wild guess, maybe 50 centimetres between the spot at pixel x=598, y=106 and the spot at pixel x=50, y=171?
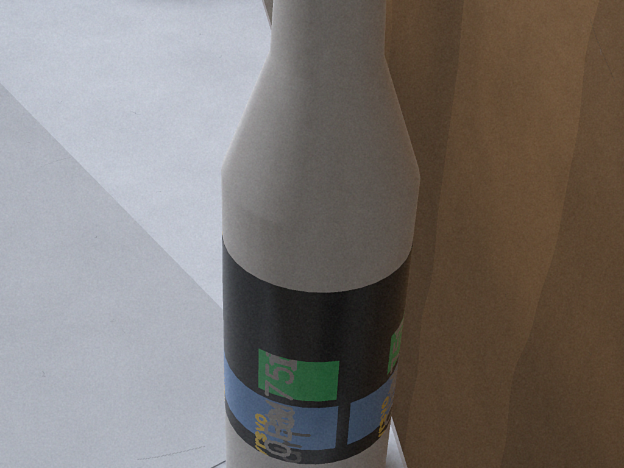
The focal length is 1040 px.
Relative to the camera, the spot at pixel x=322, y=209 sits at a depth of 29 centimetres.
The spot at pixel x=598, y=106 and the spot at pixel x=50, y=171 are 29 centimetres apart.
